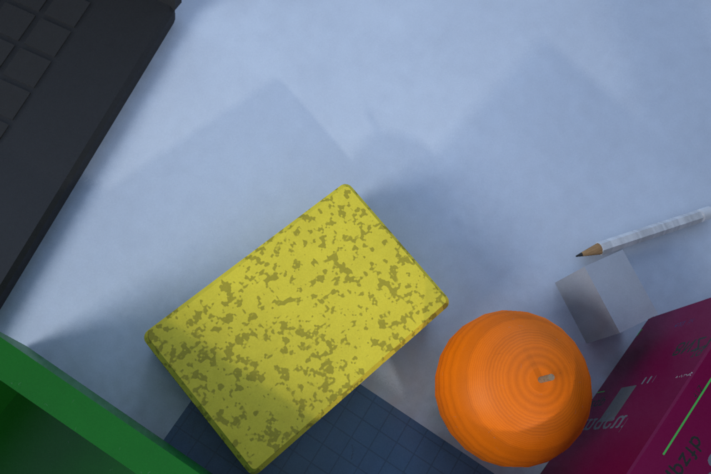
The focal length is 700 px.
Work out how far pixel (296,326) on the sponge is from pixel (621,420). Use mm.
145 mm
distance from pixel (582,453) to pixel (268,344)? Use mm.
147 mm
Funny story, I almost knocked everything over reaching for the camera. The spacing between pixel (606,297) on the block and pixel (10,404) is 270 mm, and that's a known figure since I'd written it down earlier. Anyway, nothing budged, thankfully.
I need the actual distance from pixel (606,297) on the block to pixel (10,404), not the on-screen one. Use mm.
270 mm
